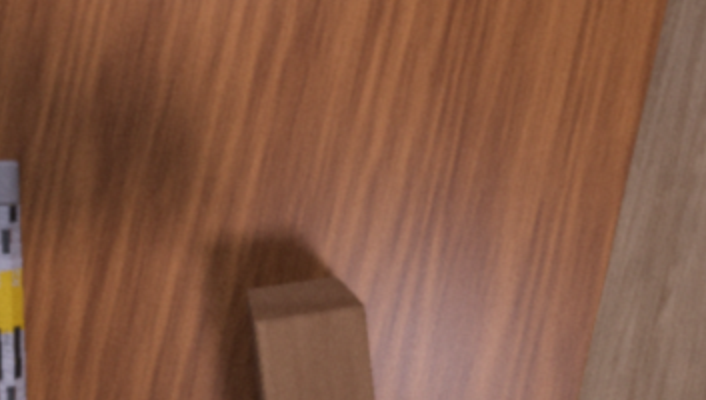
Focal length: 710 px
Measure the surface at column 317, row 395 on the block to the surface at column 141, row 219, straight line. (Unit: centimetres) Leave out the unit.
8.6
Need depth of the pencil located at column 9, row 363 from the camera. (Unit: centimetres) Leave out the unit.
22.8
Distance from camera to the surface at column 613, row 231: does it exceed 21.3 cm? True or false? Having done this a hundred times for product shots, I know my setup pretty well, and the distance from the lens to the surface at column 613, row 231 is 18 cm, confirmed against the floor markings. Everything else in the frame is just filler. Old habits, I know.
false
